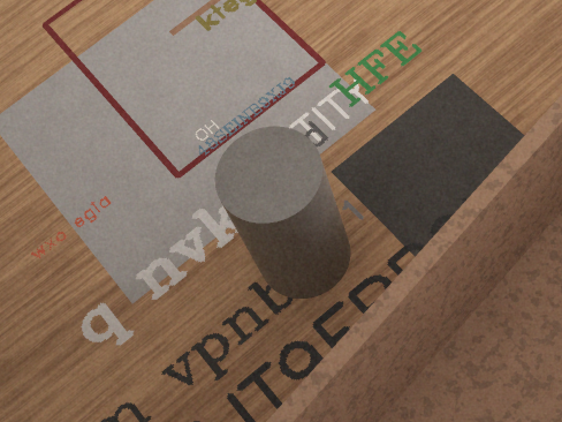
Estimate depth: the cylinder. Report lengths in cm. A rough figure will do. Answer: 32 cm
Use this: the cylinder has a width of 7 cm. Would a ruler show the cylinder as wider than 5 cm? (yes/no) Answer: yes
